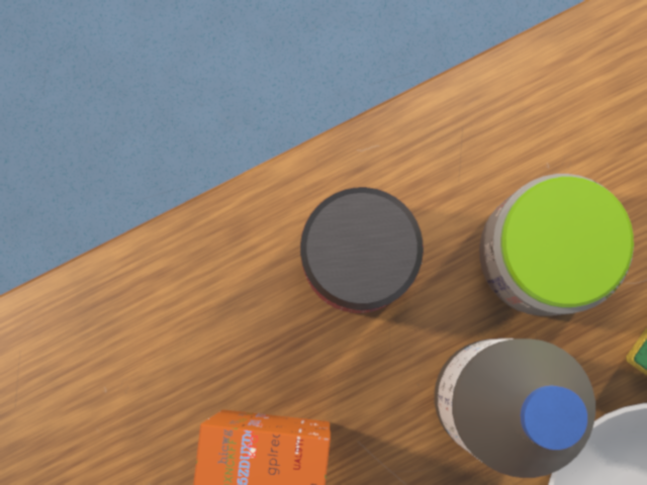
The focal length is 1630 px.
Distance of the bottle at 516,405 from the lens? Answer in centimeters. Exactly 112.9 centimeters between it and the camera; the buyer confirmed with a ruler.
That's 112.9 centimeters.

